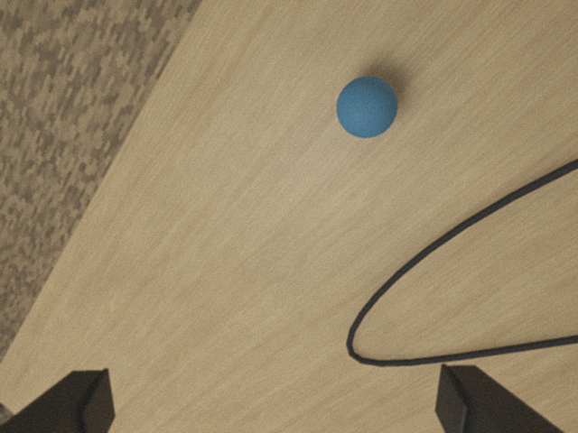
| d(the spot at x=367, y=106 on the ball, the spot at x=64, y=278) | 43.5 cm. |
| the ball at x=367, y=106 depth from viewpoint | 28.4 cm. |
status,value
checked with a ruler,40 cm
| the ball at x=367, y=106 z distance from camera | 40 cm. |
